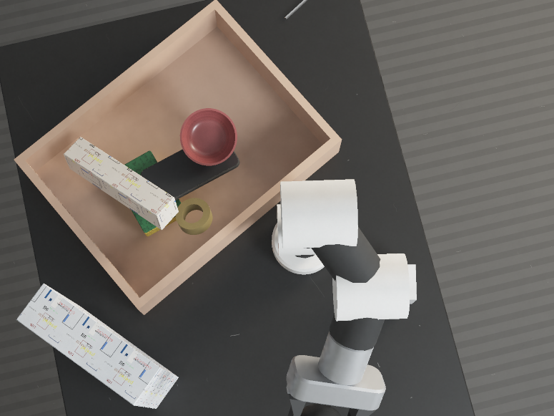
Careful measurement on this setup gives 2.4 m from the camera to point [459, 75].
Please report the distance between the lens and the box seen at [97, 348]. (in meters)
1.2 m
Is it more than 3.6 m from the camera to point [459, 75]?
no
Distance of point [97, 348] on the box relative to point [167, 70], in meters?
0.48 m
